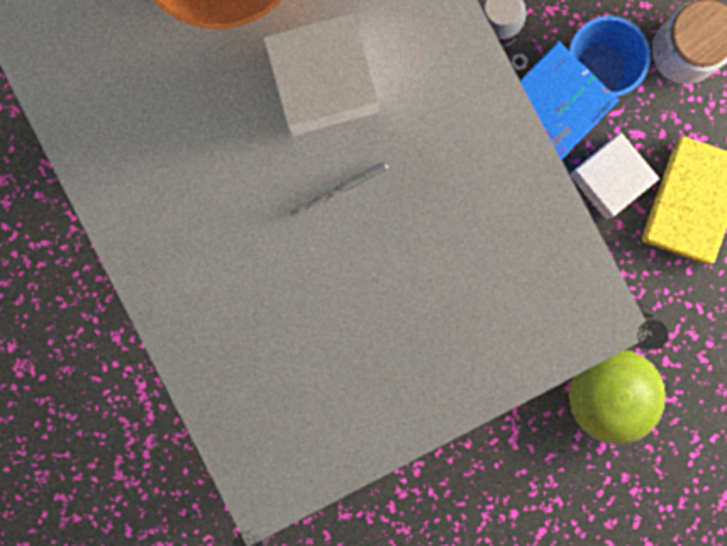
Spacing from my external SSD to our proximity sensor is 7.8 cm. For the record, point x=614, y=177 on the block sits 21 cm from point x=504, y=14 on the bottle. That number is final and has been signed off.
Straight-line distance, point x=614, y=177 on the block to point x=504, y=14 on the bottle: 21 cm.
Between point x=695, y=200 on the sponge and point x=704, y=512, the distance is 33.8 cm.
